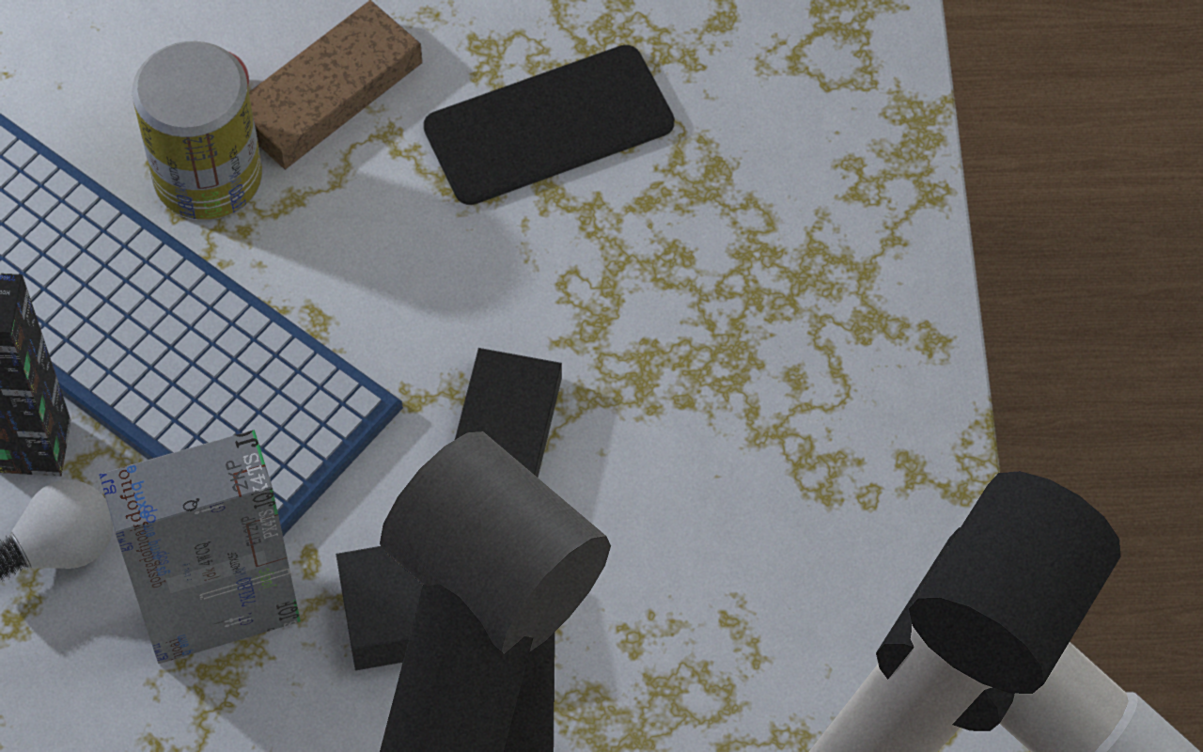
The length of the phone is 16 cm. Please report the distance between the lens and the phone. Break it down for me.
Actual size ~ 16.0 cm, as given
Opposite edges: (439, 163), (656, 84)
Size in pixels = sqrt((656 - 439)**2 + (163 - 84)**2) = 231 px
Focal length ~ 2860 px
Depth = focal length * actual size / size in pixels = 2860 * 16.0 / 231 = 198.1 cm
